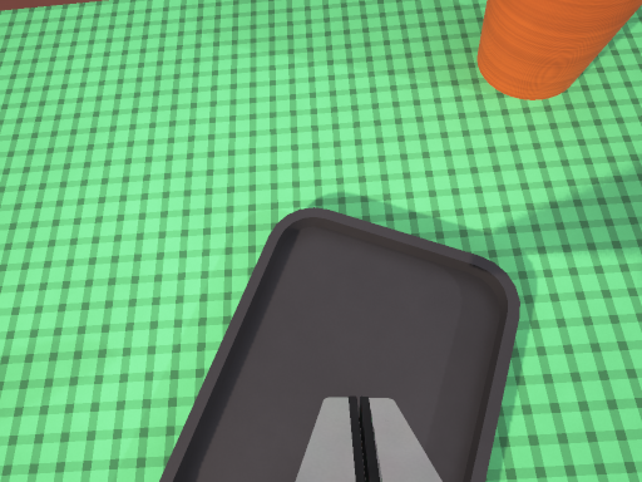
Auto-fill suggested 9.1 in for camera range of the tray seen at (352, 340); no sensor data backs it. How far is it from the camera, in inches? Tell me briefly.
The tray seen at (352, 340) has a depth from the camera of 8 in.
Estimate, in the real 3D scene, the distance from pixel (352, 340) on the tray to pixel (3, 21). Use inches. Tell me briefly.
From pixel (352, 340) on the tray to pixel (3, 21) it is 12.7 in.
